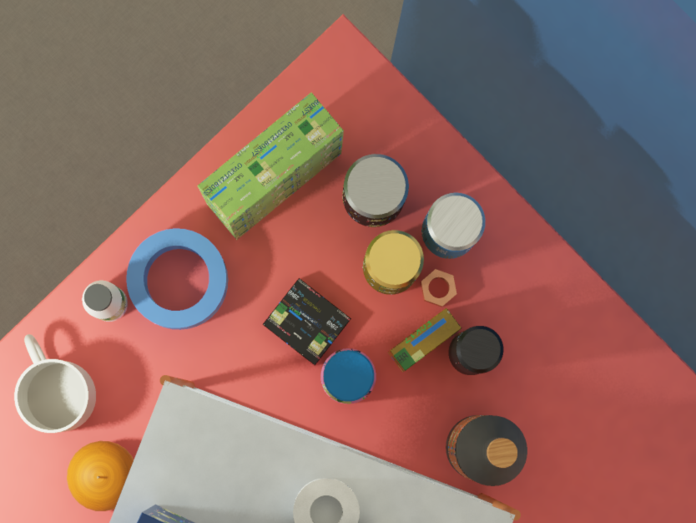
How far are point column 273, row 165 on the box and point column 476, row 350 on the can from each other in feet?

1 foot

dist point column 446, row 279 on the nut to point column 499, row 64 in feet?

1.3 feet

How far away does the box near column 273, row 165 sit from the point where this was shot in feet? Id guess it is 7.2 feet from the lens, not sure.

6.8 feet

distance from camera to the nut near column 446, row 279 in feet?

7.4 feet

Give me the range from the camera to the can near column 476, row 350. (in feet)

7 feet

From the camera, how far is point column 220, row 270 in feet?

7.3 feet

